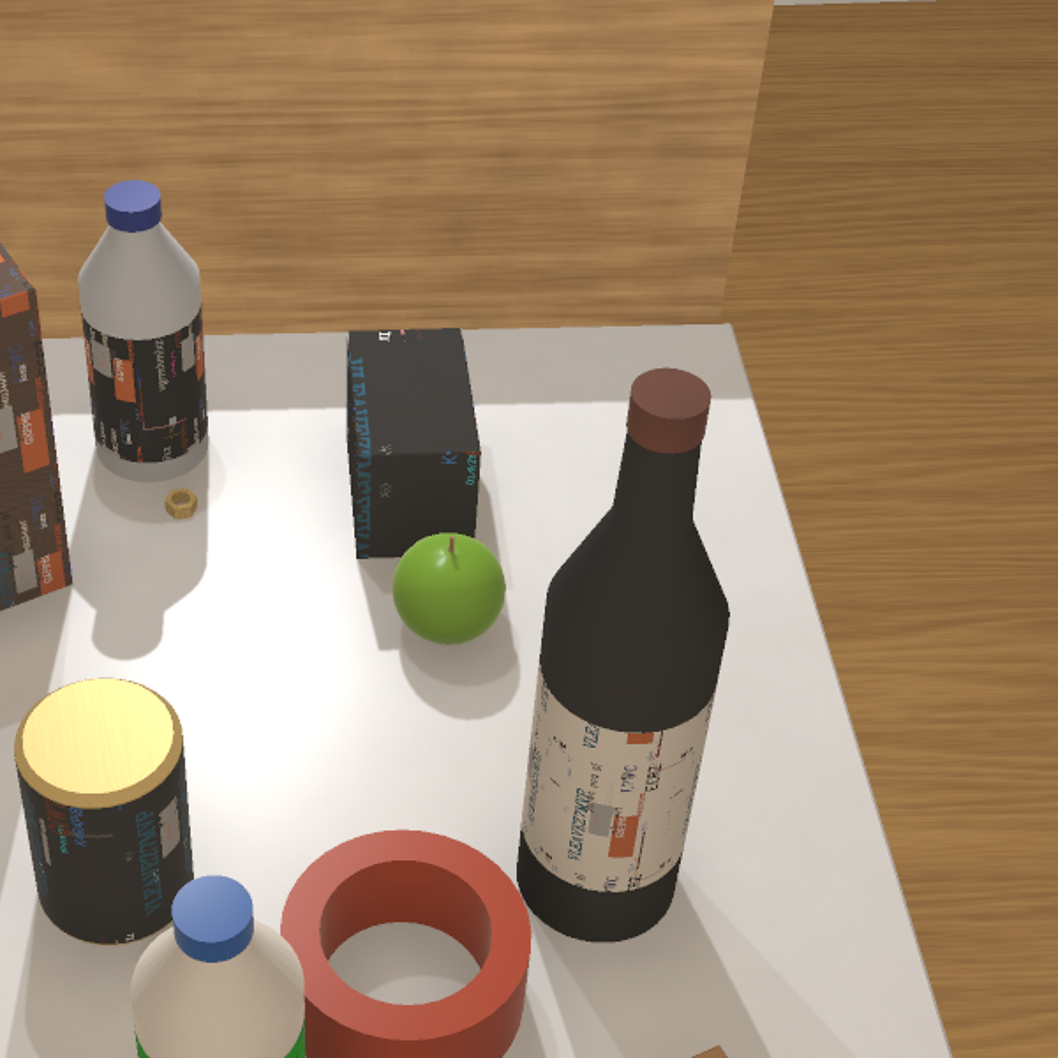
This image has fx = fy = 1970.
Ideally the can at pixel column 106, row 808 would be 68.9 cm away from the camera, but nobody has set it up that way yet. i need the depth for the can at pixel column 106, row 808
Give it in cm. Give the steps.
Real size ≈ 7.2 cm
Opposite edges: (24, 818), (188, 805)
Apparent size = √((188 − 24)² + (818 − 805)²) = 165 px
Distance from the camera = focal length × real size ÷ apparent size = 1970 × 7.2 ÷ 165 = 86.0 cm
